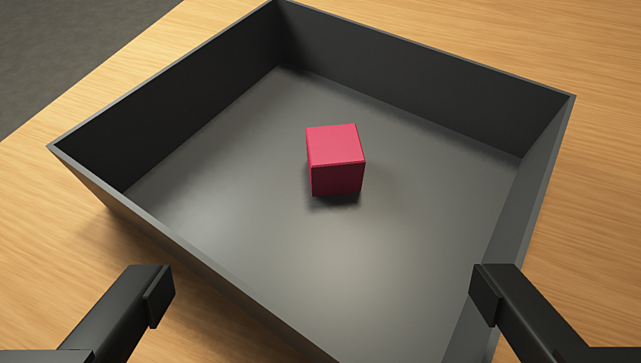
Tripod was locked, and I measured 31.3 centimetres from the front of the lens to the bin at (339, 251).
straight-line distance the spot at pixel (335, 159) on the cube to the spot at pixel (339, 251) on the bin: 8.7 centimetres
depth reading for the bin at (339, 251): 31.3 centimetres
